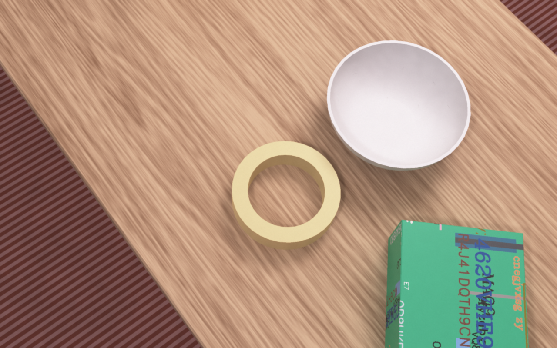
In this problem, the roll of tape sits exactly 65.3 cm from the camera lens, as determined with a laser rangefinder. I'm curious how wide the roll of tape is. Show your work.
Distance ≈ 65.3 cm, as given
Endpoints: (232, 195), (340, 195)
Span in pixels = 340 − 232 = 108 px
Focal length ≈ 680 px
Actual span = distance × span in pixels / focal length = 65.3 × 108 / 680 = 10.4 cm
